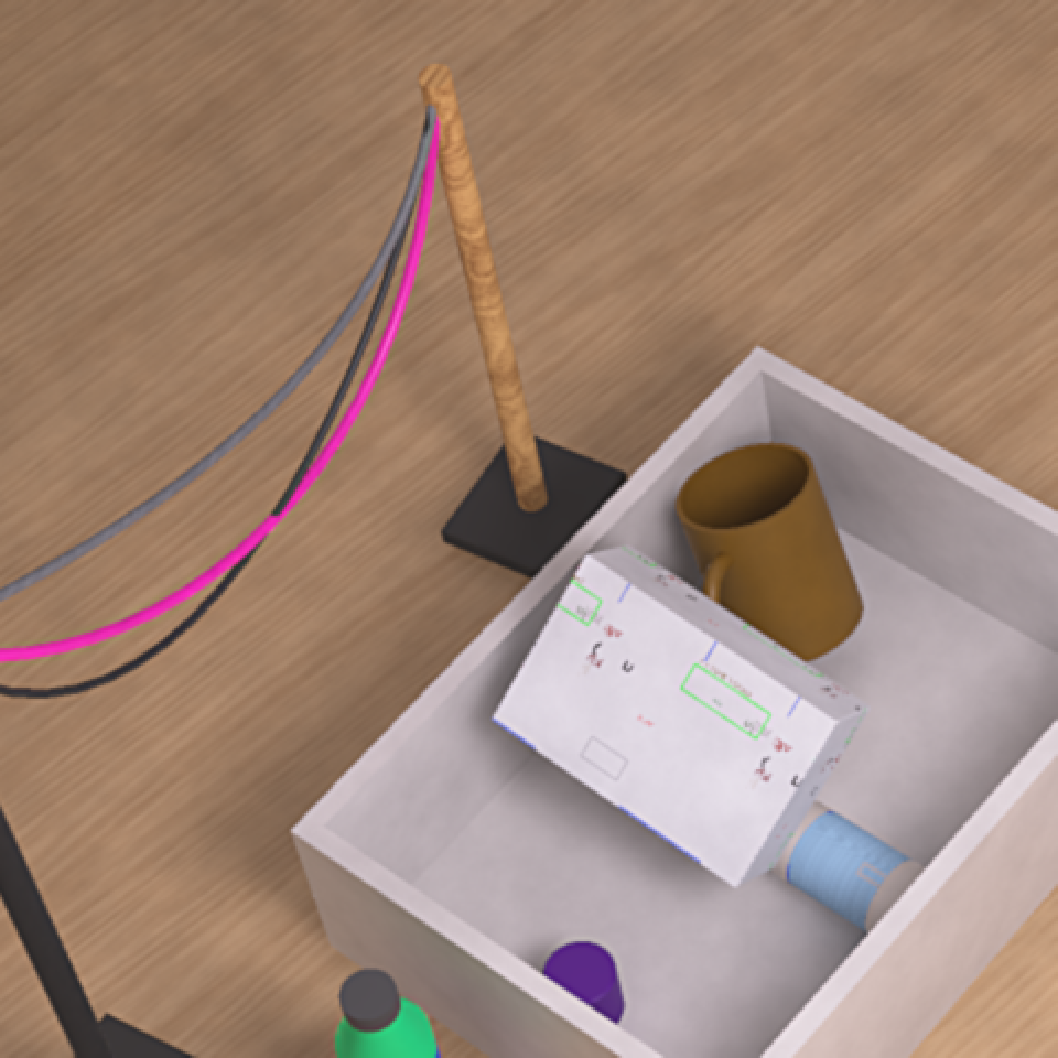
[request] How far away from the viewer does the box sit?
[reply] Roughly 2.11 metres from the viewpoint.
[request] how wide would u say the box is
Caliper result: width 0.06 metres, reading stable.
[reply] It's 0.06 metres.
